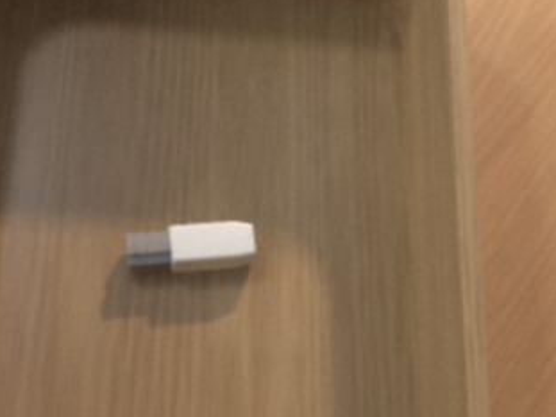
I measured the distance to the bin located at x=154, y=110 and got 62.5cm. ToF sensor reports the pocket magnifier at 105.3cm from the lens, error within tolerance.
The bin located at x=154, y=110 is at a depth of 62.5cm.
